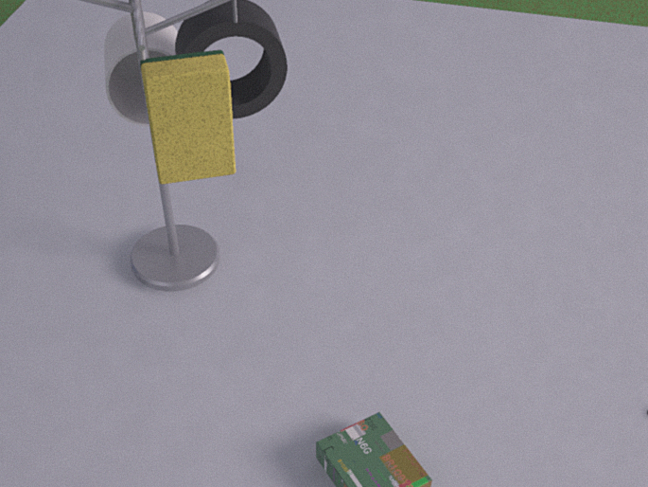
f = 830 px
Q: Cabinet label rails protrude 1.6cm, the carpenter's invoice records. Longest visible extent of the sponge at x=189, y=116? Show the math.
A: Distance ≈ 69.7 cm
Edge pixels: (182, 54), (200, 178)
Span in pixels = √((200 − 182)² + (178 − 54)²) = 125 px
Real span = distance × span in pixels / focal length = 69.7 × 125 / 830 = 10.5 cm
